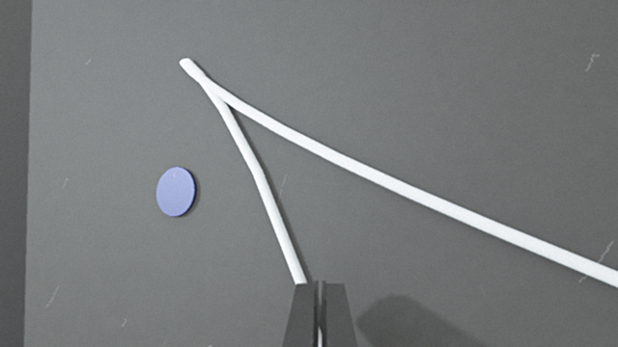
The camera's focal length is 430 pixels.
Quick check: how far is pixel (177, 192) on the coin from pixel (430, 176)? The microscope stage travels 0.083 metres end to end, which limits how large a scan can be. 0.101 metres.
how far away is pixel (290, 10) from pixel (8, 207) 2.014 metres.
